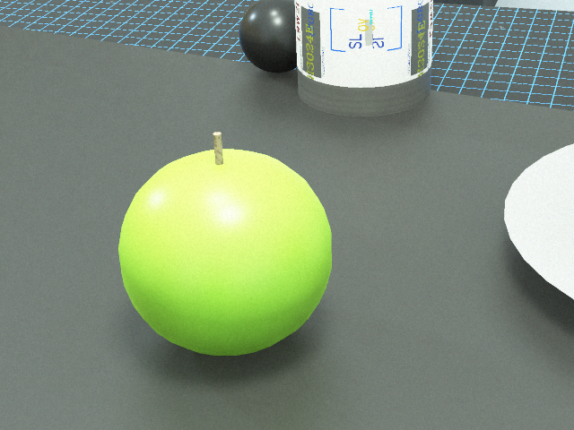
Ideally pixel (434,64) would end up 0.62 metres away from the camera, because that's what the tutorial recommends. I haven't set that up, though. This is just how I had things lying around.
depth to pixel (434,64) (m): 0.575
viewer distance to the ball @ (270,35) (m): 0.539
